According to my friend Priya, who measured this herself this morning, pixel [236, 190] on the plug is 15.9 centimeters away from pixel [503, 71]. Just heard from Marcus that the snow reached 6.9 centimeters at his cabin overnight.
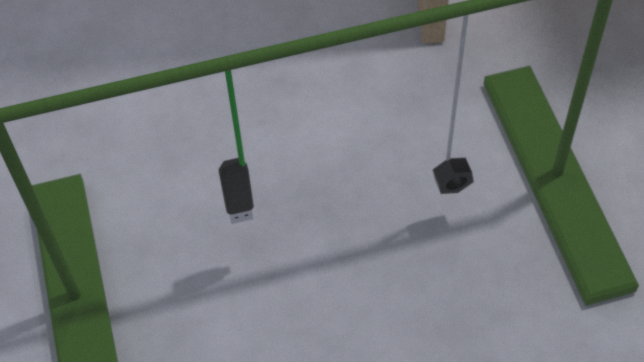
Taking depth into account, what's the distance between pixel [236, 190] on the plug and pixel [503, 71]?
15.9 centimeters
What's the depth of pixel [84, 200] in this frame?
45.6 centimeters
